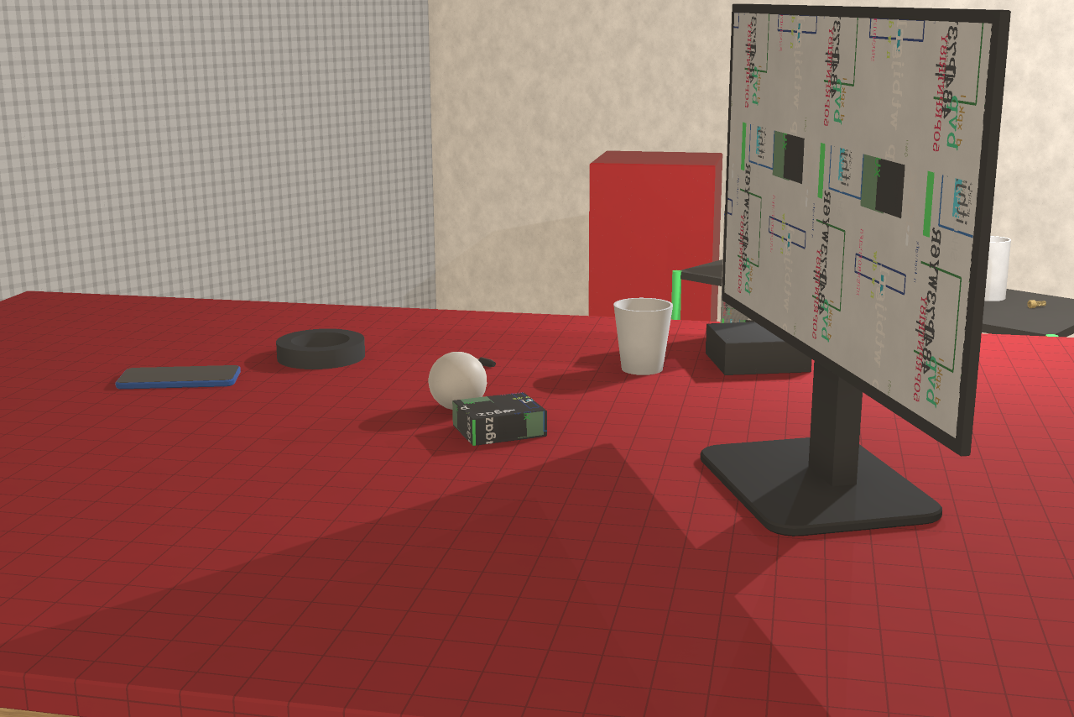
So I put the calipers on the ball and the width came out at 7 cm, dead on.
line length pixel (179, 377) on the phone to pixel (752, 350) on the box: 76 cm
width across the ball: 7 cm
